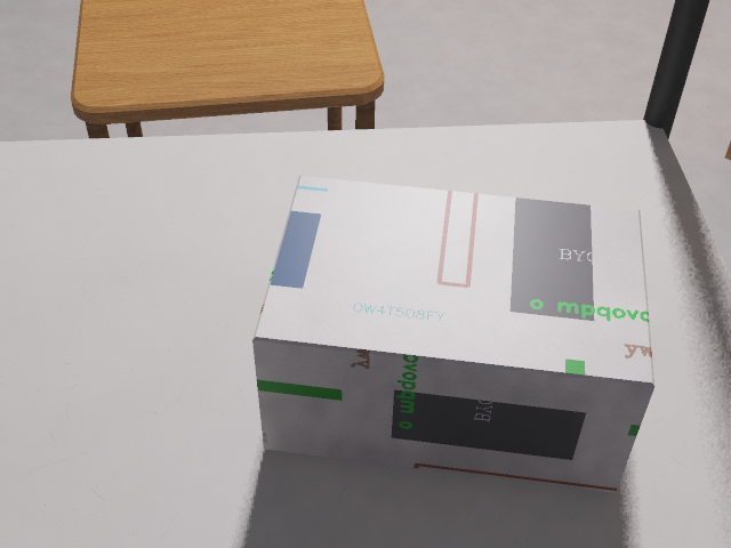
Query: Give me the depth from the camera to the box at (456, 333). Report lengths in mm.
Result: Its depth is about 299 mm.
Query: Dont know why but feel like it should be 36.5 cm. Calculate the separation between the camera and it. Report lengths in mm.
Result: Estimated at 299 mm.
